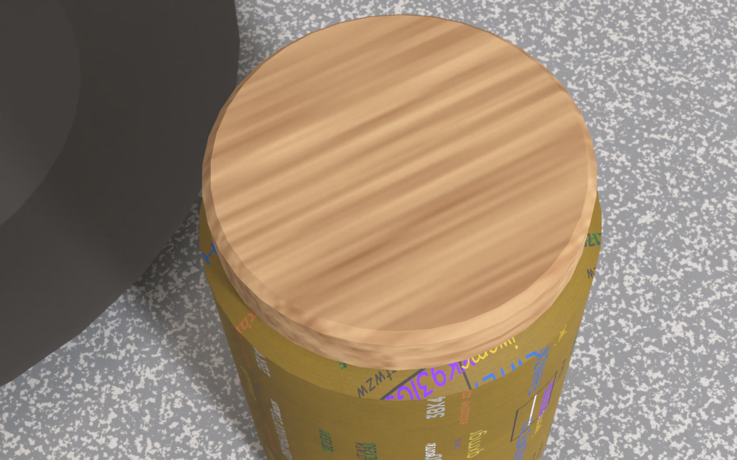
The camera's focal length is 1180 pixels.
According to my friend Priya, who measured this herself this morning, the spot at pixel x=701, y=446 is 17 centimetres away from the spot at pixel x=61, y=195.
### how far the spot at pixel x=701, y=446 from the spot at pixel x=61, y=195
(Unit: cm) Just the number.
17

